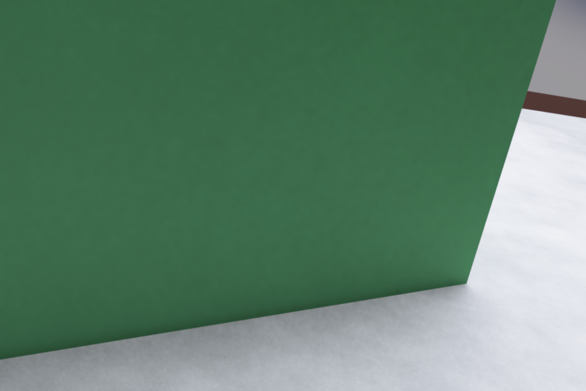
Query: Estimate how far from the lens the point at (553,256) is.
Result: Around 562 millimeters.
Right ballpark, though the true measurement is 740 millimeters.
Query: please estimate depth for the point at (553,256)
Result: Using the given value, 740 millimeters.
